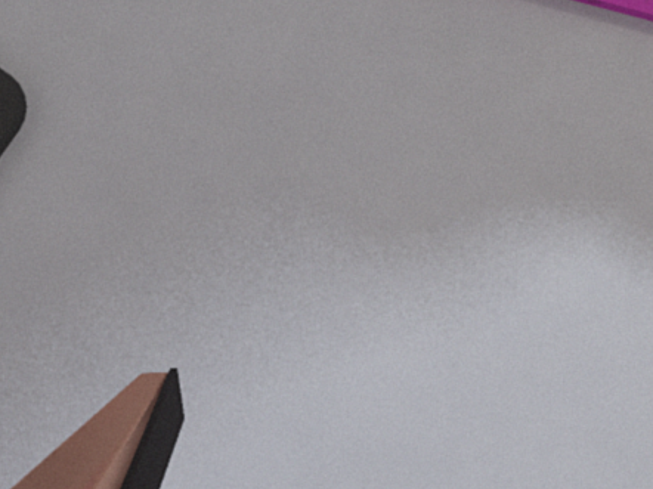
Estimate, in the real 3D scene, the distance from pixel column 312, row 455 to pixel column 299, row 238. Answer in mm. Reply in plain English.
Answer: They're about 35mm apart.
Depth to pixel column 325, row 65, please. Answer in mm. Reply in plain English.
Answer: 135mm.
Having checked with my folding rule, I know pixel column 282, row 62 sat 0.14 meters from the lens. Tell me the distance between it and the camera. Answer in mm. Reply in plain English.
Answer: The camera is 140mm from pixel column 282, row 62.
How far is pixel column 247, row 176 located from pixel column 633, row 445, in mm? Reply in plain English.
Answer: 79mm
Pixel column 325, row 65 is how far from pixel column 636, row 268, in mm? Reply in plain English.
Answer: I get 63mm.
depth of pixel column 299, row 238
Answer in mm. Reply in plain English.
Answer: Depth: 138mm.
